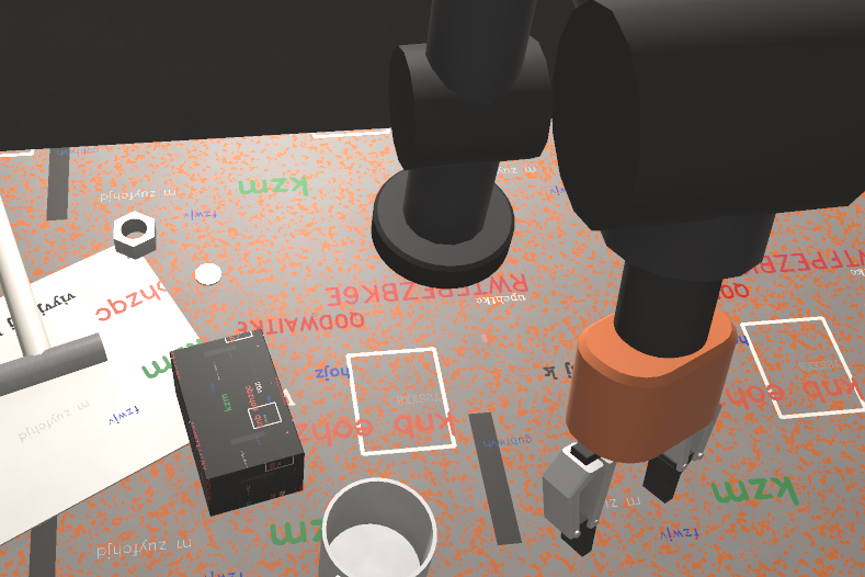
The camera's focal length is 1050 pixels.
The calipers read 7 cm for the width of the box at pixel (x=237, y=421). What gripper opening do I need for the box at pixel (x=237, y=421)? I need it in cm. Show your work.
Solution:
True size = 7.0 cm (from the question)
Answer: 7.0 cm
